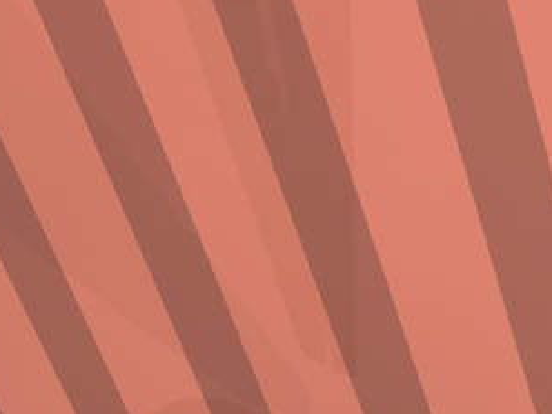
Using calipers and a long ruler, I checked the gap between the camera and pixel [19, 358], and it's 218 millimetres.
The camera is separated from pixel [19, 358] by 218 millimetres.
